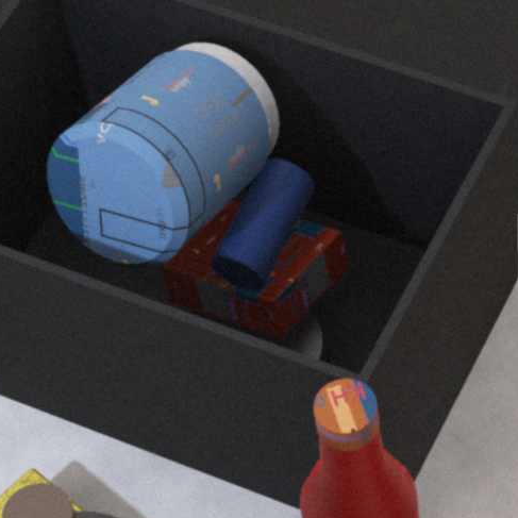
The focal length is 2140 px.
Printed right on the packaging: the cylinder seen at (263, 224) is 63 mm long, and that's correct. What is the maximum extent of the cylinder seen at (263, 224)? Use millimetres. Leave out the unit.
63
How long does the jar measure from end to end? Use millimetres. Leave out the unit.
115
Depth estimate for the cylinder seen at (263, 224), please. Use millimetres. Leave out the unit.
990
